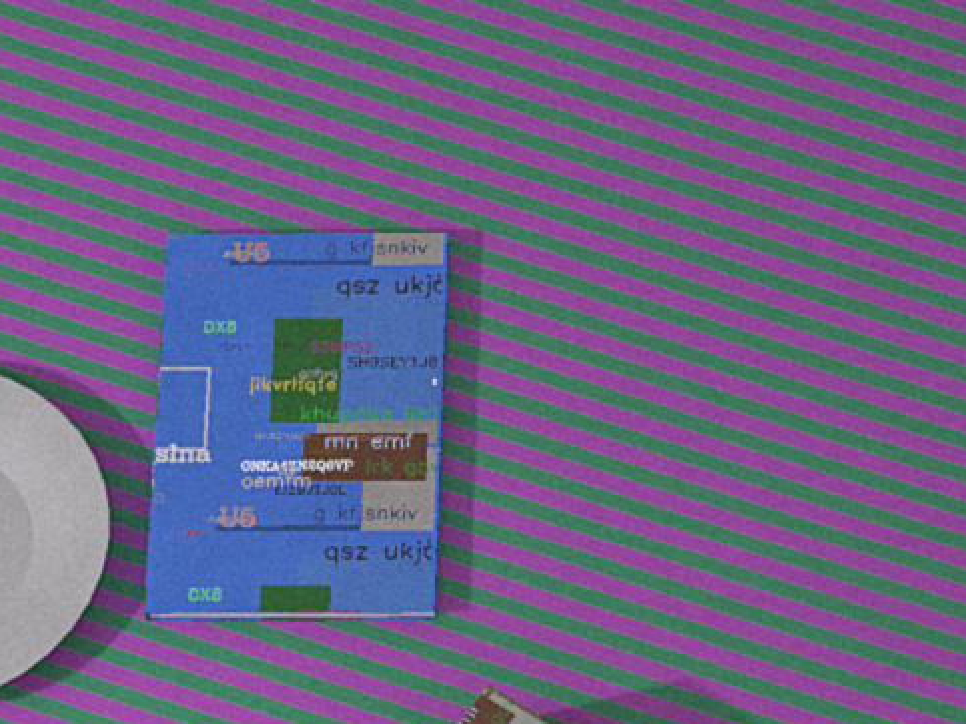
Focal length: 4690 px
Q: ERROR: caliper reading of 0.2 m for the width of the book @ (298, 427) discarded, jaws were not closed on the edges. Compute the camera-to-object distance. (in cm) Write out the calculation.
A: Real span ≈ 17.0 cm
Endpoints: (156, 422), (442, 433)
Apparent span = √((442 − 156)² + (433 − 422)²) = 286 px
Depth = focal length × real span / apparent span = 4690 × 17.0 / 286 = 278.8 cm
